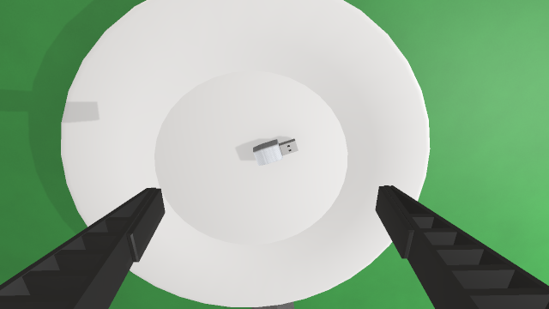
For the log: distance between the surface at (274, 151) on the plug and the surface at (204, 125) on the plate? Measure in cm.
5.2 centimetres
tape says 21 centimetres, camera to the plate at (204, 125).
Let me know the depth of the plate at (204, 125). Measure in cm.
The camera is 21 centimetres from the plate at (204, 125).
